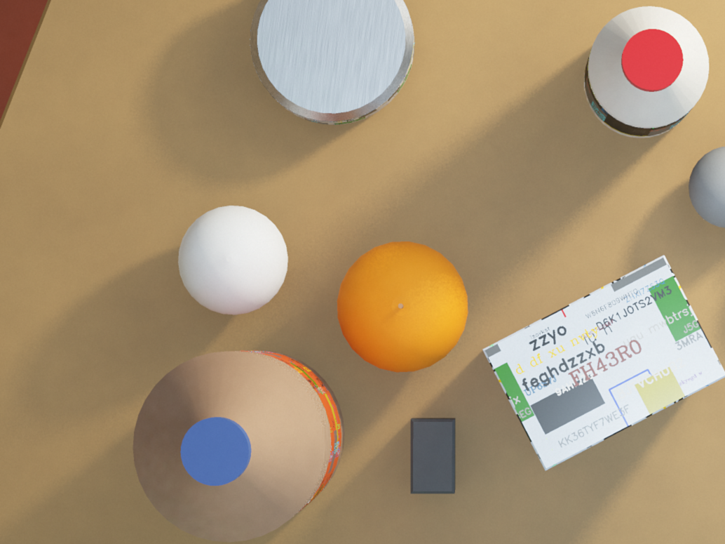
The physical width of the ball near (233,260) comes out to 0.06 m.
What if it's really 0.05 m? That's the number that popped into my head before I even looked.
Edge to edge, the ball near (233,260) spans 0.06 m.
